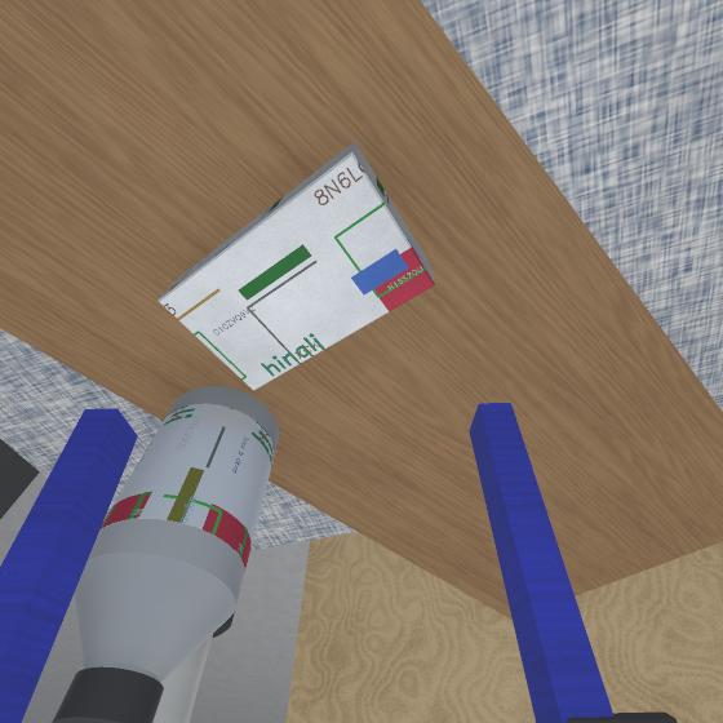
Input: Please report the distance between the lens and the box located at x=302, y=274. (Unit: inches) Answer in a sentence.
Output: Seen from the camera, the box located at x=302, y=274 lies at a depth of 6.4 in.
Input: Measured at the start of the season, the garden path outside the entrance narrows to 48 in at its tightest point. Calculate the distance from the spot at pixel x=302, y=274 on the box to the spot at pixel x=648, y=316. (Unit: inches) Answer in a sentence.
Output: The straight-line distance between the spot at pixel x=302, y=274 on the box and the spot at pixel x=648, y=316 is 6.6 in.
